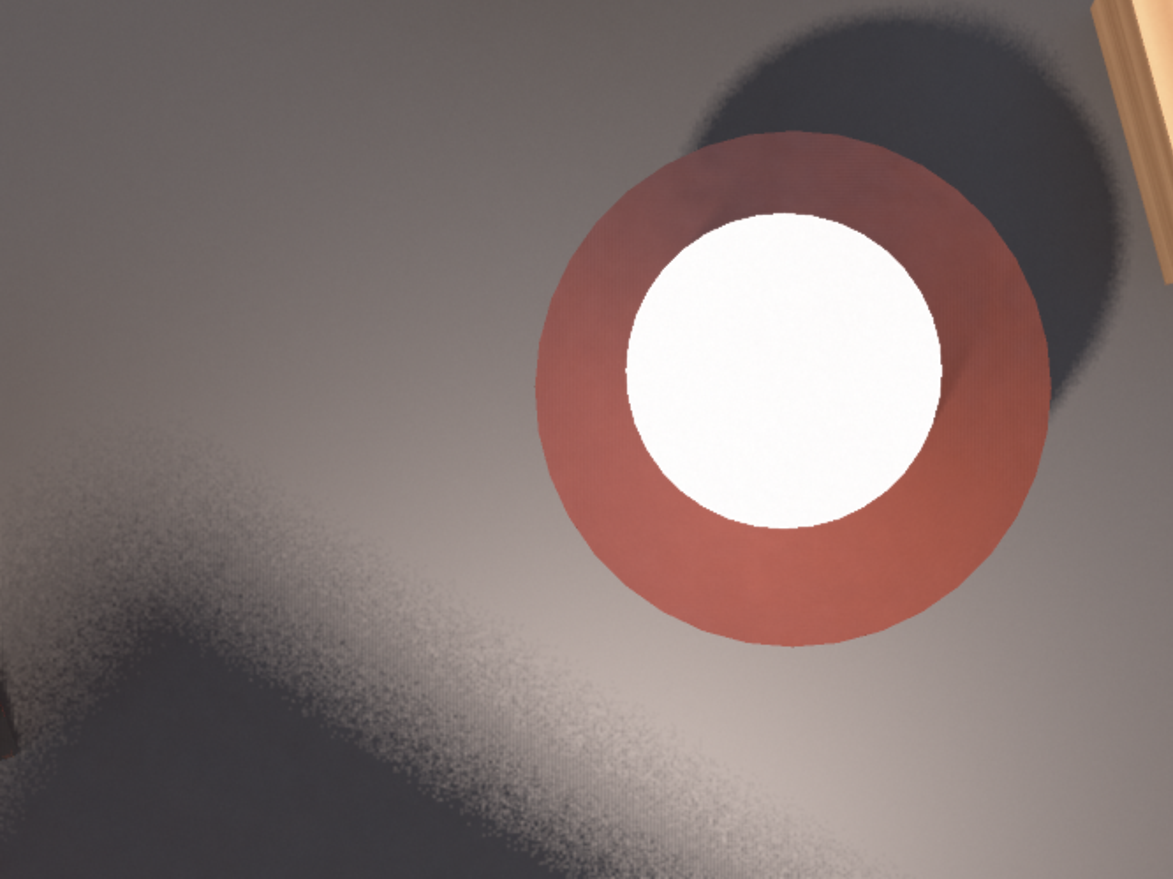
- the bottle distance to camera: 25.3 centimetres
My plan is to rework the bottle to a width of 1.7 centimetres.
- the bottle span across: 5.6 centimetres
